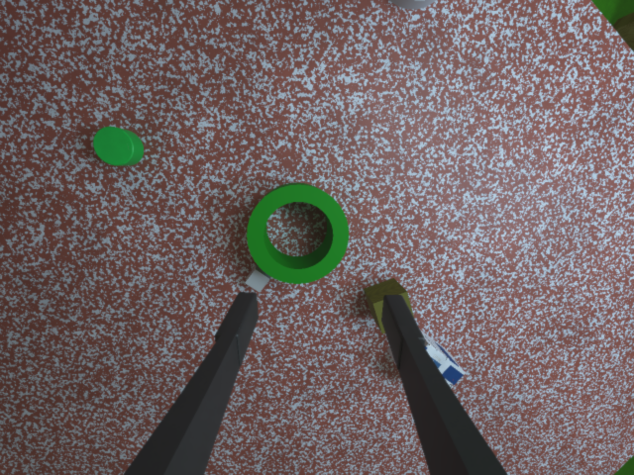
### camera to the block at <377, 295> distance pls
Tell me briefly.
The camera is separated from the block at <377, 295> by 35.5 centimetres.

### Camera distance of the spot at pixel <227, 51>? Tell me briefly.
In camera coordinates, the spot at pixel <227, 51> has a depth of 30.1 centimetres.

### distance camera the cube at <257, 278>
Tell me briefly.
The camera sees the cube at <257, 278> at a depth of 34.2 centimetres.

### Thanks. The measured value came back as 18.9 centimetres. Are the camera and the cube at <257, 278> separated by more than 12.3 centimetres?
yep

